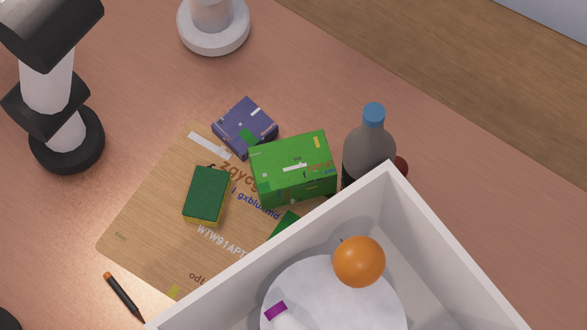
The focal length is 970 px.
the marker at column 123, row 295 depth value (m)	1.5
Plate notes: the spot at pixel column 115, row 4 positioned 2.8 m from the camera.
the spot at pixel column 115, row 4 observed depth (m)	2.8
